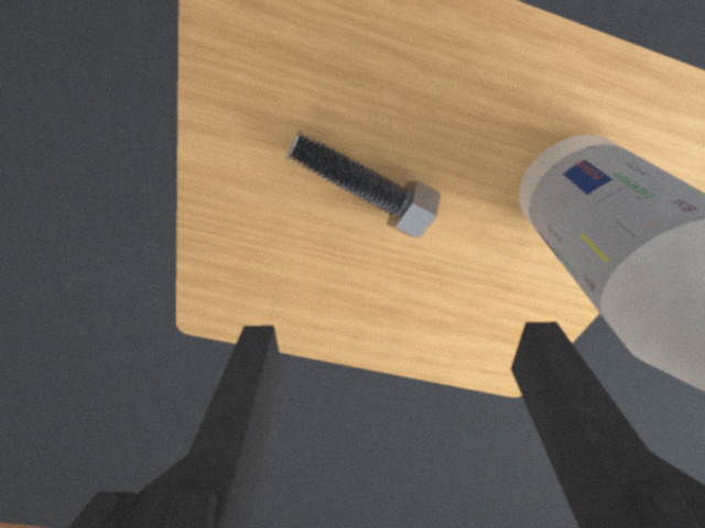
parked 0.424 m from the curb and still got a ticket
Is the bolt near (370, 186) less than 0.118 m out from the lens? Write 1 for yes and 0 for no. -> 0
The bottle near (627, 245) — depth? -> The range from the camera to the bottle near (627, 245) is 0.122 m.
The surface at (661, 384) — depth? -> The depth of the surface at (661, 384) is 0.289 m.
